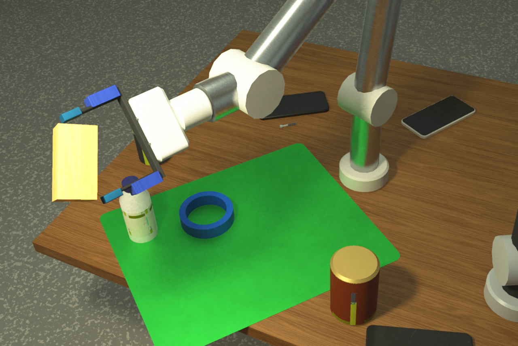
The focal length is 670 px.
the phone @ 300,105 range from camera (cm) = 148
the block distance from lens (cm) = 78.9
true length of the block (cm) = 9.1
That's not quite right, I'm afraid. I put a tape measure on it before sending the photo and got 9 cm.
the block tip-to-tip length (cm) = 9
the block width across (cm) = 5.1
